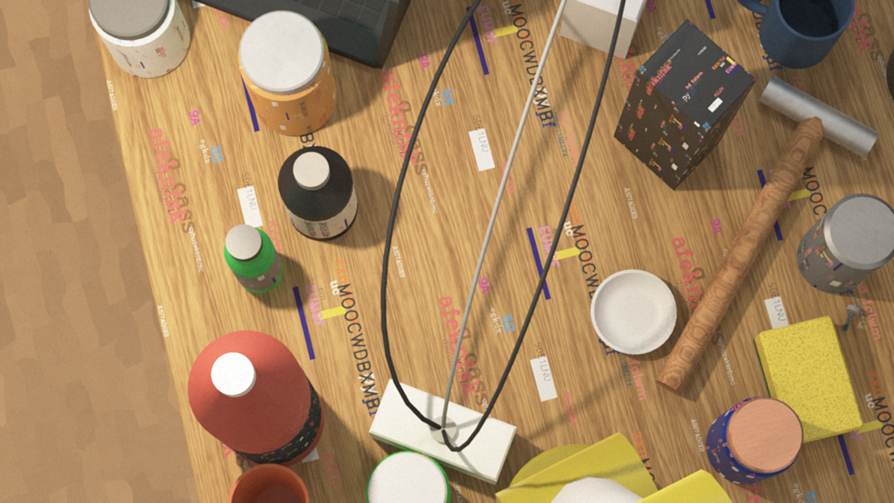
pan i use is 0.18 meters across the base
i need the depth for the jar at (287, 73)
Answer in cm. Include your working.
Real size ~ 7.6 cm
Opposite edges: (244, 82), (331, 63)
Apparent size = sqrt((331 - 244)**2 + (82 - 63)**2) = 89 px
Focal length ~ 1690 px
Distance = focal length * real size / apparent size = 1690 * 7.6 / 89 = 144.3 cm
